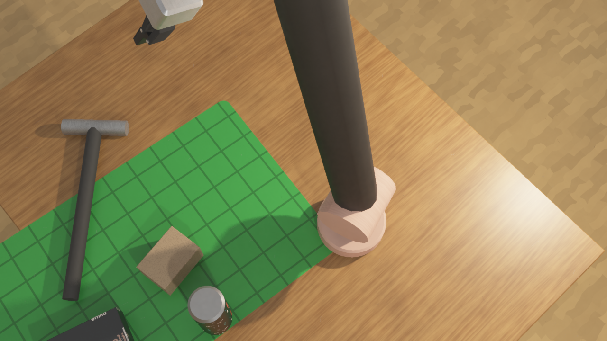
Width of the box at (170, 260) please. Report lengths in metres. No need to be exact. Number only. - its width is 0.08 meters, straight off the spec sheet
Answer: 0.08
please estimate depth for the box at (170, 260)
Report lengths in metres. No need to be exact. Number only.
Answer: 1.01
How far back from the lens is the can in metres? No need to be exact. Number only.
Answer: 0.91
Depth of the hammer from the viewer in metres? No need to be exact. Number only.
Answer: 1.07
